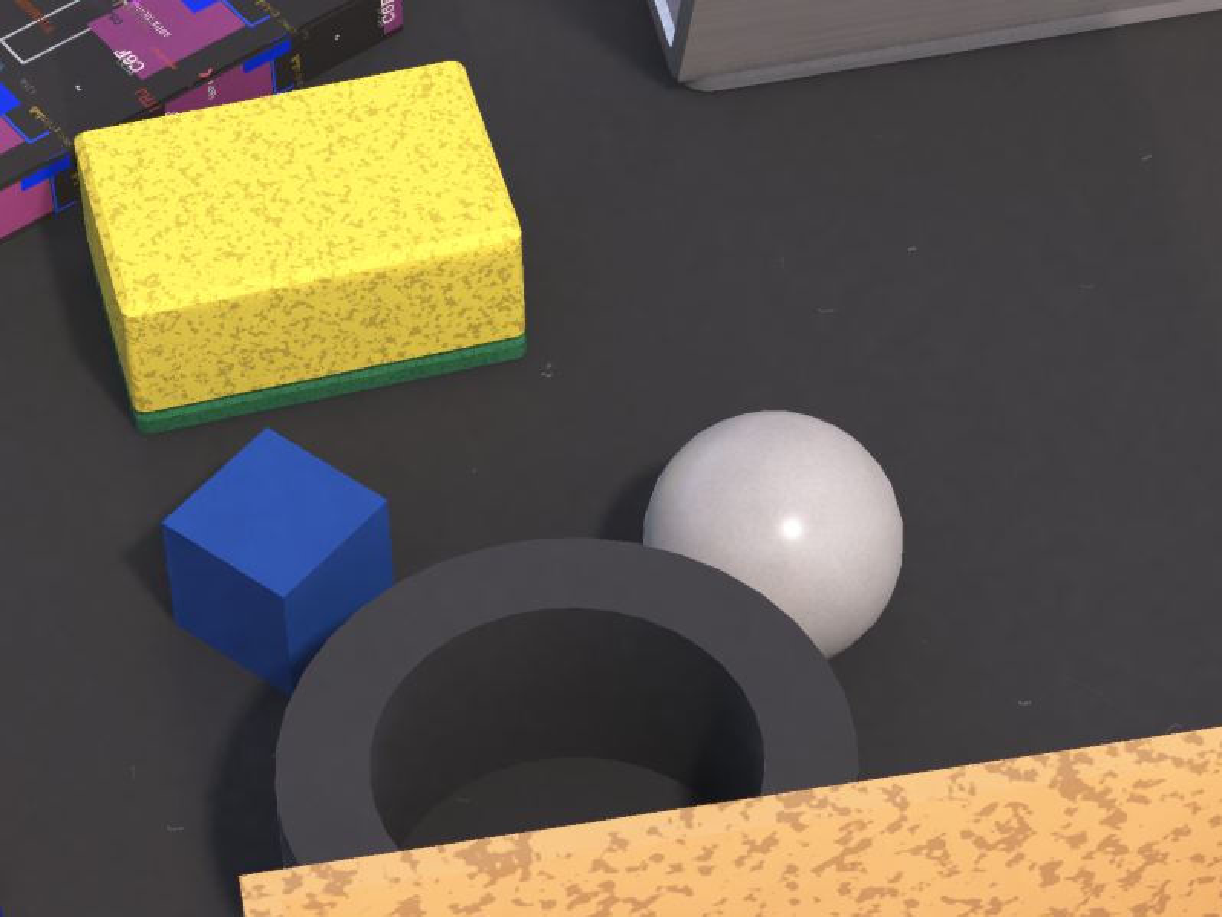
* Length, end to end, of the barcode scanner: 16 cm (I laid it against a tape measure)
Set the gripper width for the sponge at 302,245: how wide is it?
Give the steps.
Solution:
Distance from the camera ≈ 107.9 cm
Edge pixels: (98, 286), (510, 204)
Size in the image = √((510 - 98)² + (286 - 204)²) = 420 px
Focal length ≈ 5070 px
True size = distance from the camera × size in the image / focal length = 107.9 × 420 / 5070 = 8.9 cm
